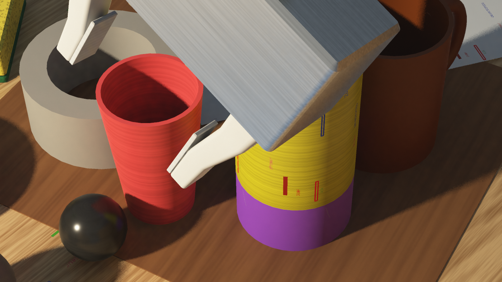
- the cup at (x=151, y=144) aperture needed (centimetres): 5.7
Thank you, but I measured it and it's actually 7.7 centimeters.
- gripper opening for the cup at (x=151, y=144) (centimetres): 7.7
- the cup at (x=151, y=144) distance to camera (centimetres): 88.8
